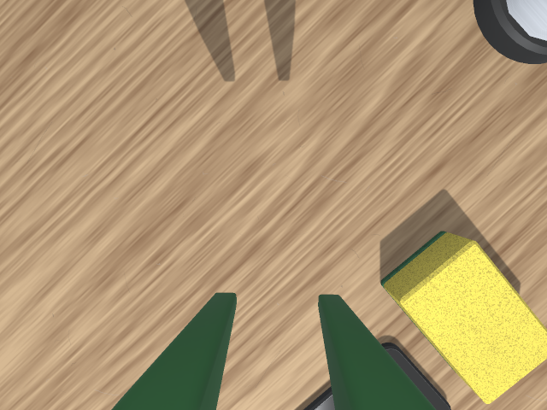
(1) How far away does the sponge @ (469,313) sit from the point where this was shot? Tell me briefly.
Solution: Approximately 8.2 in.
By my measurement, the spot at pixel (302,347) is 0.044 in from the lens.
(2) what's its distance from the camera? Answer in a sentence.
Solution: About 9.8 in, going by the photo. Is 0.044 in a typo?
